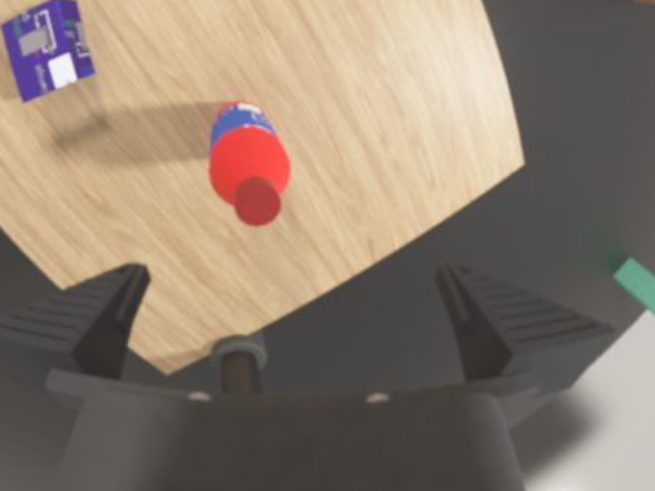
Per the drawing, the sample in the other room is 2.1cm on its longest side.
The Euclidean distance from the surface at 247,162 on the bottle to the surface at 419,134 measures 28cm.
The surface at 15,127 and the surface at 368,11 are 42.8cm apart.
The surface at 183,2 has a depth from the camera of 28cm.
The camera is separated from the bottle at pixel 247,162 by 23.3cm.
